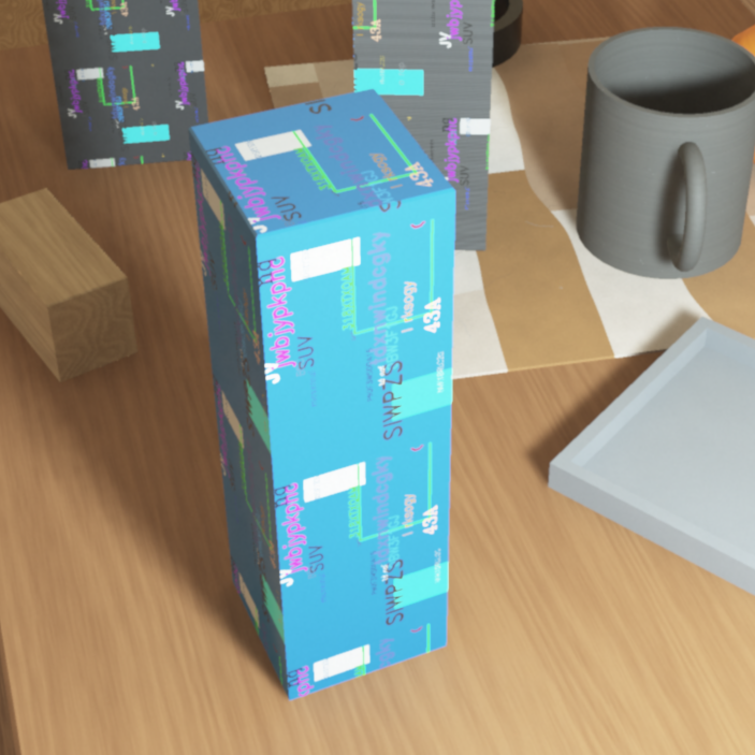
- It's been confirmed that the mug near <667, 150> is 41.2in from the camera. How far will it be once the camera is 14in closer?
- That would be 27.2in.
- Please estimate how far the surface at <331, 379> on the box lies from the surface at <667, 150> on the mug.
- 15.6in
